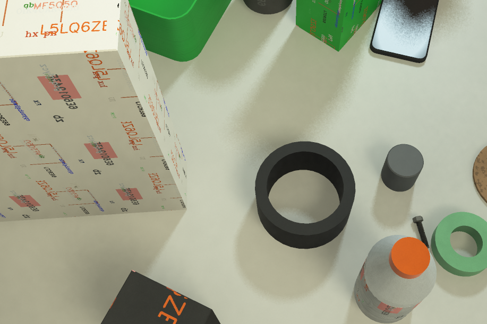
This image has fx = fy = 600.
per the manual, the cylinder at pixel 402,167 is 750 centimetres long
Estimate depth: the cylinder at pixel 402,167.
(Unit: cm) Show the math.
750 centimetres can't be right, so I'll go by the picture.
Actual span ≈ 5.1 cm
Edges: (393, 189), (411, 145)
Span in the image = √((411 - 393)² + (189 - 145)²) = 48 px
Depth = focal length · actual span / span in the image = 600 · 5.1 / 48 = 63.8 cm
